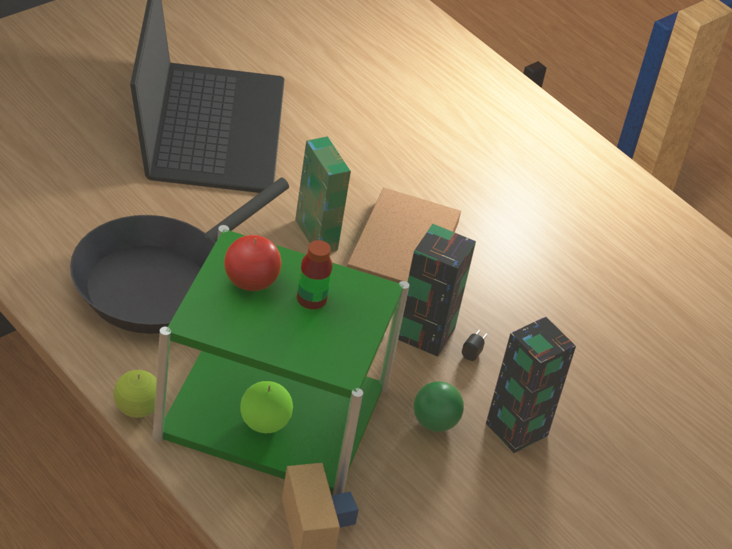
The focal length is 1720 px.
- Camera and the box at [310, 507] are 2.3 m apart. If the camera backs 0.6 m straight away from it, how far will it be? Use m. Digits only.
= 2.9
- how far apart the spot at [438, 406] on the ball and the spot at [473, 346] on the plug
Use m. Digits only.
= 0.17
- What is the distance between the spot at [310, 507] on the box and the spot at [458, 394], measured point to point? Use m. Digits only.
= 0.32
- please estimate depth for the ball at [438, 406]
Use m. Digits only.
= 2.47
